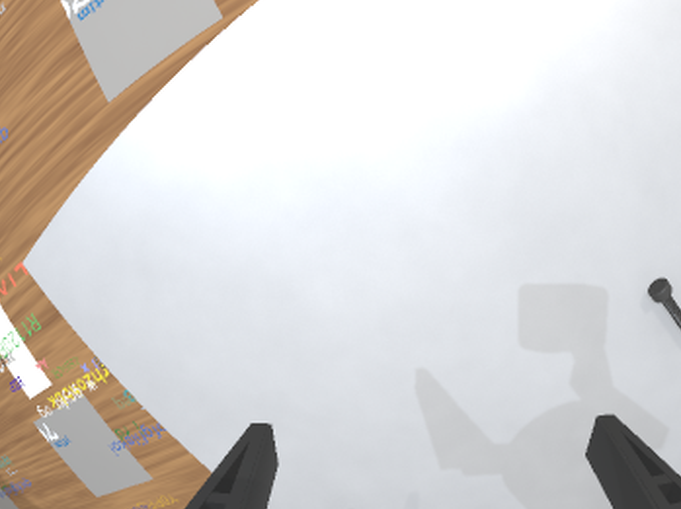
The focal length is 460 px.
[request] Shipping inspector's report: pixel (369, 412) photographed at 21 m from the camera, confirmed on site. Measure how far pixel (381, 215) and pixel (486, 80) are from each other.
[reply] 6.9 cm
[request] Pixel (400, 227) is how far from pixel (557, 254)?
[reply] 6.9 cm
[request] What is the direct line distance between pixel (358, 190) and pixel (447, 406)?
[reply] 11.1 cm
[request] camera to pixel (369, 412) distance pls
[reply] Roughly 21.3 cm. The 21 m figure must have the wrong number or unit.
